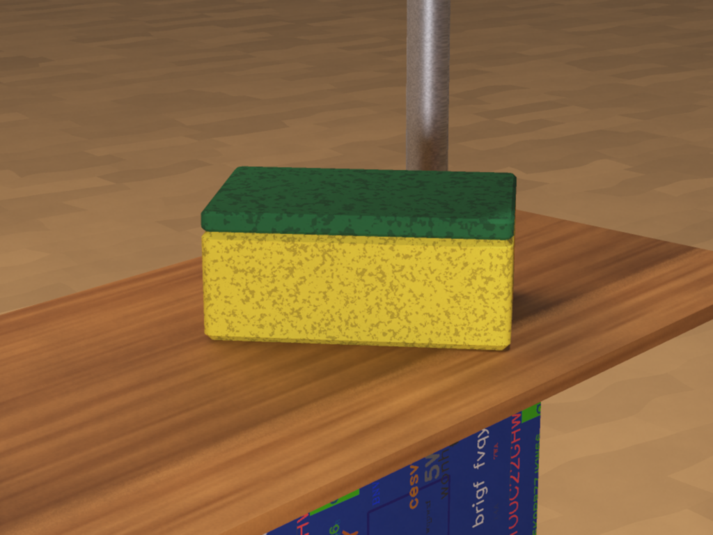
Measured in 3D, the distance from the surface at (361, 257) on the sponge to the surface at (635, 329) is 3.5 in.
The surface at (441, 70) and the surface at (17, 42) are 80.9 in apart.
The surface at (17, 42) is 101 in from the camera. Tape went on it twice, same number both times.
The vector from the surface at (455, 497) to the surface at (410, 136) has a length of 7.1 in.
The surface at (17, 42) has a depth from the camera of 101 in.
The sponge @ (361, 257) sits 17.8 in from the camera.
